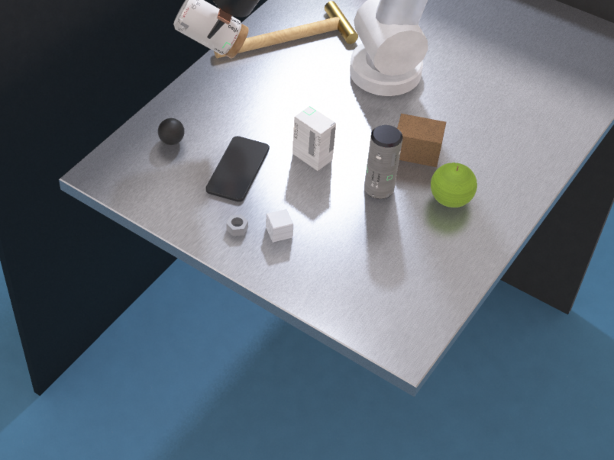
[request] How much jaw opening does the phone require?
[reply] 0.07 meters.
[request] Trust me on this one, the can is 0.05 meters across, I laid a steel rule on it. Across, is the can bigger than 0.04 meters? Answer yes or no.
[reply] Yes.
